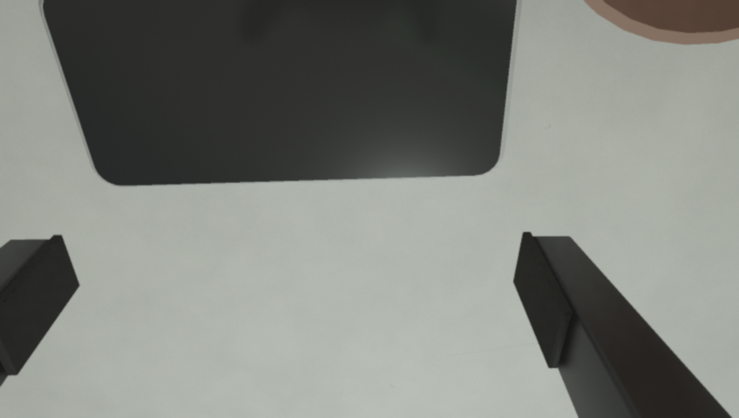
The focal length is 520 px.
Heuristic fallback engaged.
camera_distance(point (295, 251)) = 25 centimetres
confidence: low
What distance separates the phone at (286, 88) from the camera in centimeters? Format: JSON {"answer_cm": 16.5}
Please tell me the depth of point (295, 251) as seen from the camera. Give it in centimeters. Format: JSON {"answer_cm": 20.8}
